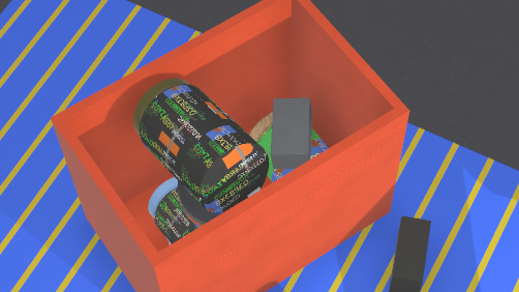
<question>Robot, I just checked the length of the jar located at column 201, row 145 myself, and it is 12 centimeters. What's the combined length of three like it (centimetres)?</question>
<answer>36 cm</answer>
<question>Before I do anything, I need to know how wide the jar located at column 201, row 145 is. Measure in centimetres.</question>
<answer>6.2 cm</answer>
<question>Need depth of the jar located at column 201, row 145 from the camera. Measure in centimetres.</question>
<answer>78.9 cm</answer>
